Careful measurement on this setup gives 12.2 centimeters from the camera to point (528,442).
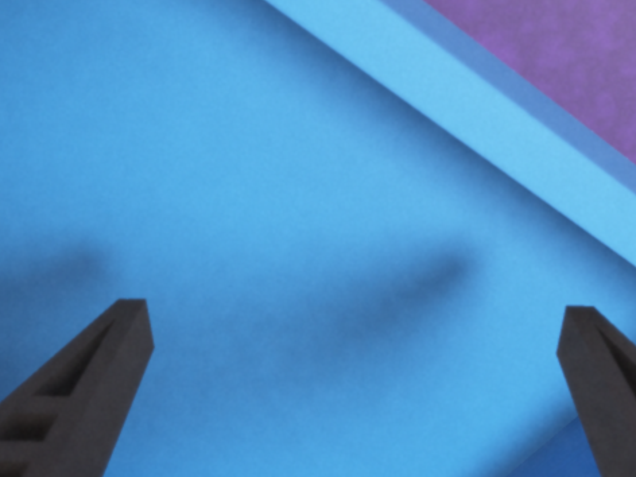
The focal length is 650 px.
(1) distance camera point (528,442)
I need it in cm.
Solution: 12.2
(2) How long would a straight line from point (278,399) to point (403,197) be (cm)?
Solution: 4.7
